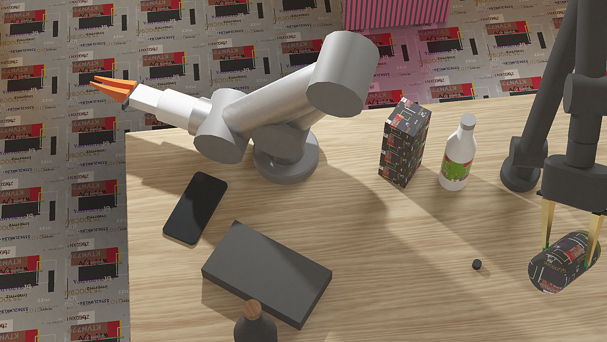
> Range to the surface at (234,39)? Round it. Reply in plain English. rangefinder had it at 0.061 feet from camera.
0.061 feet can't be right. It looks like about 11 feet.
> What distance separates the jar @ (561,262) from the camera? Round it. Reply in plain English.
It's roughly 5 feet from the lens.
